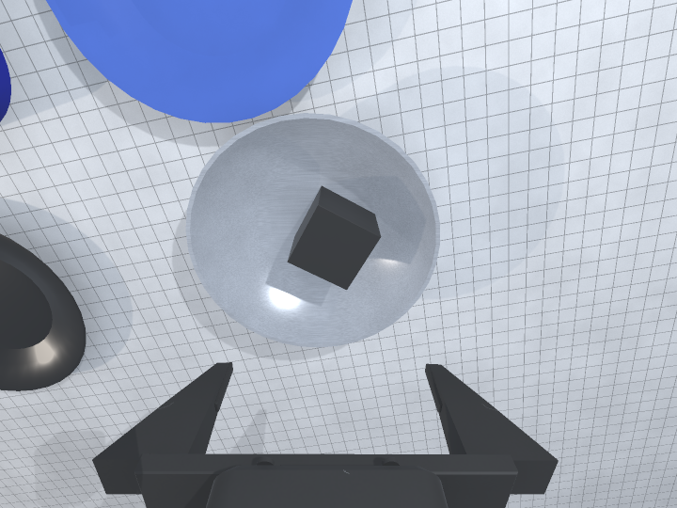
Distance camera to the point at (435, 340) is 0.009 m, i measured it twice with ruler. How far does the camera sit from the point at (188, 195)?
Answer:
I'd estimate 0.299 m.
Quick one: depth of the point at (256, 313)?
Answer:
0.305 m, roughly.
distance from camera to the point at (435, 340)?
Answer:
Roughly 0.363 m. The 0.009 m figure must have the wrong number or unit.
